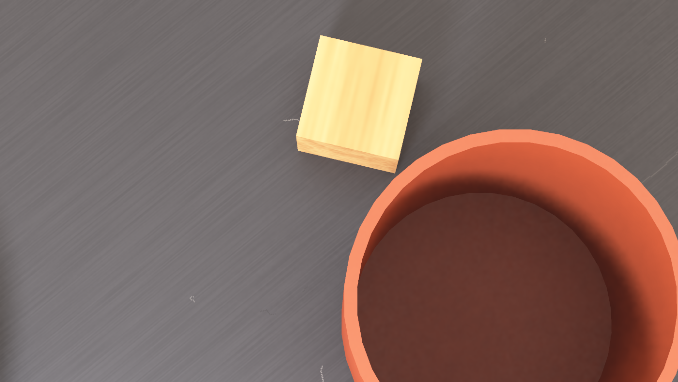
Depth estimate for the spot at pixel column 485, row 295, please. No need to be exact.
0.53 m
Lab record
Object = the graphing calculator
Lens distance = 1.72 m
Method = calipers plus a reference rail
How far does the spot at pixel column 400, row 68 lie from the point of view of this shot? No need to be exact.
0.51 m
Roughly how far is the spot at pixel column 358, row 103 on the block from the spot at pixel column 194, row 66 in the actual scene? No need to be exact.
0.06 m
